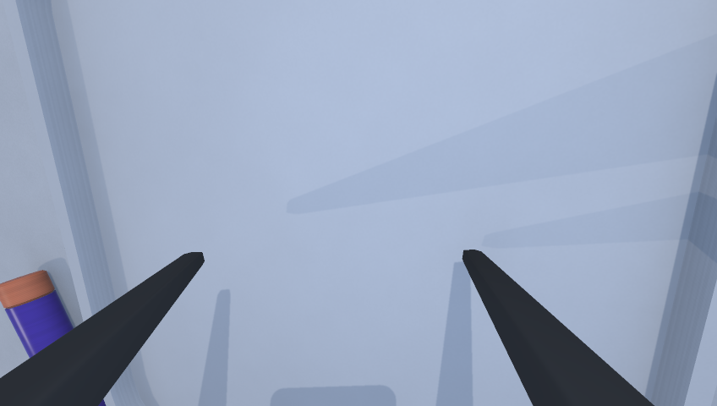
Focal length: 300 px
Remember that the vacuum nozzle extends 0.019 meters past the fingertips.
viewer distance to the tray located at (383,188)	0.1 meters
